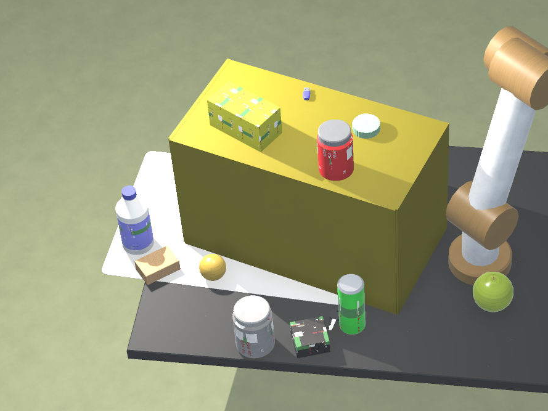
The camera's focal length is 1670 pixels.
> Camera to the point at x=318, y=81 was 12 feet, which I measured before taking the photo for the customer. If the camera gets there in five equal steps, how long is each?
2.4 feet
